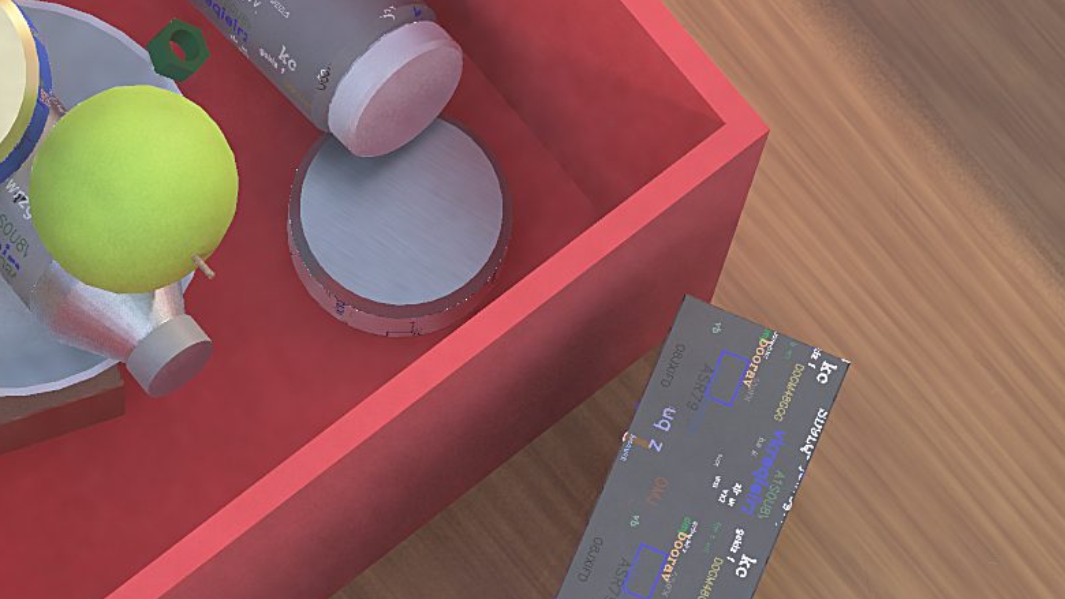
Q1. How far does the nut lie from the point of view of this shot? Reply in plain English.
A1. The distance from the camera to the nut is 2.1 meters.

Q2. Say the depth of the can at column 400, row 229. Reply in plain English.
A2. The distance between the lens and the can at column 400, row 229 is 2.13 meters.

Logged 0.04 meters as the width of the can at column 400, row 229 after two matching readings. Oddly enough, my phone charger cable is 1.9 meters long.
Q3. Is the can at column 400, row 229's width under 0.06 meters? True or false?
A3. True.

